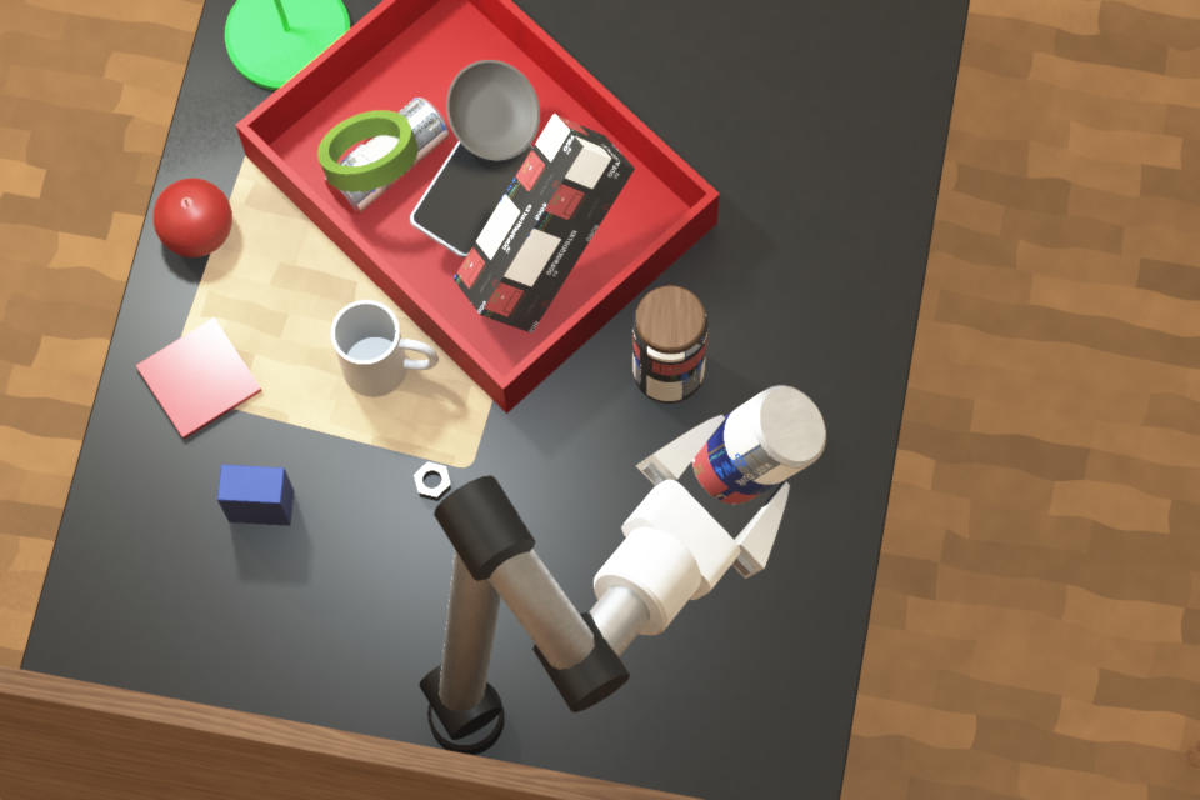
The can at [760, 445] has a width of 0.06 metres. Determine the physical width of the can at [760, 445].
0.06 metres
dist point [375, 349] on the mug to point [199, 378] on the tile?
Around 0.15 metres
